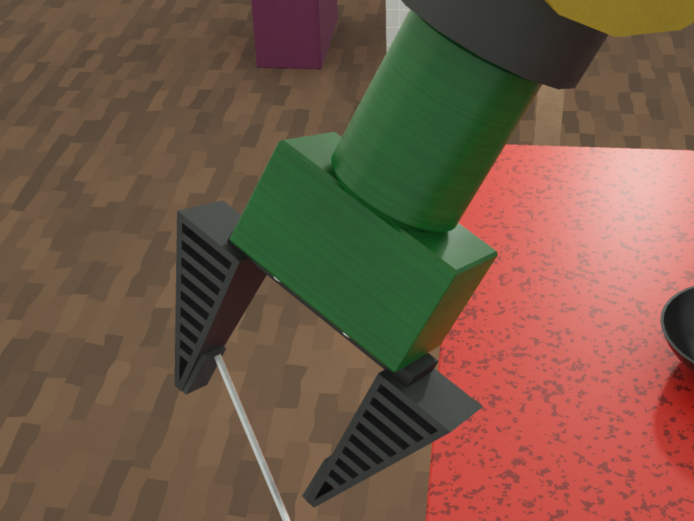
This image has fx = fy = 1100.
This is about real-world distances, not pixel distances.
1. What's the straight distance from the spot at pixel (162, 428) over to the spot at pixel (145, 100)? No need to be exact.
~149 centimetres
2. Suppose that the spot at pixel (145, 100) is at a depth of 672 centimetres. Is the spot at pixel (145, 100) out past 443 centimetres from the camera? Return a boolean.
true
